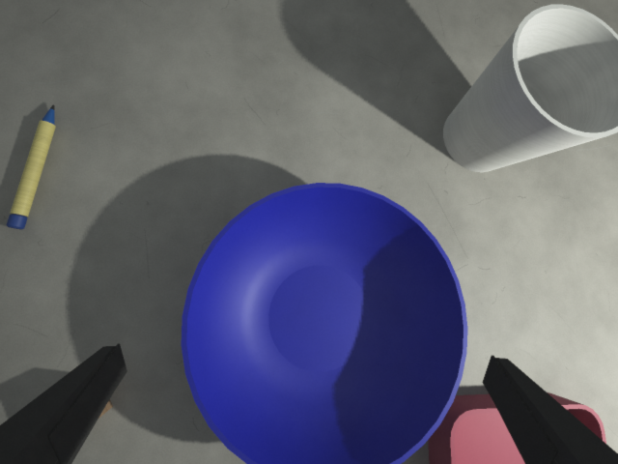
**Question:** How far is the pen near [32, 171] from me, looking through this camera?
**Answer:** 22 cm.

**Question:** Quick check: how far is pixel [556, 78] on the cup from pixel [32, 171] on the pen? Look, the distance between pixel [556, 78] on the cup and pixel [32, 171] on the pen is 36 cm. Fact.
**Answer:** 36 cm.

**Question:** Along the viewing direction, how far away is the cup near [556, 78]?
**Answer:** 23.1 cm.

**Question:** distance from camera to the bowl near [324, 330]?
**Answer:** 22.2 cm.

